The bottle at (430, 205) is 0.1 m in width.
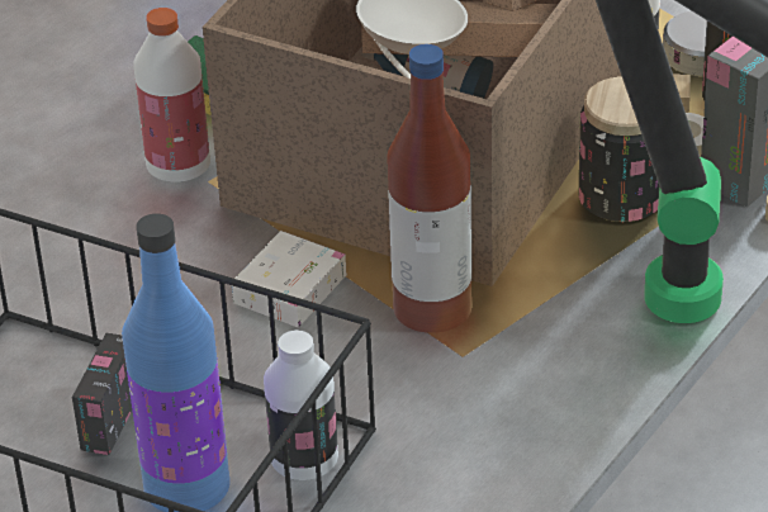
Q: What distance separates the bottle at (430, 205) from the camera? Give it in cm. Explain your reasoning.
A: Actual span = 10.0 cm (from the question)
Endpoints: (388, 189), (469, 187)
Span in the image = √((469 − 388)² + (189 − 187)²) = 81 px
Focal length ≈ 2460 px
Depth = focal length × actual span / span in the image = 2460 × 10.0 / 81 = 303.7 cm
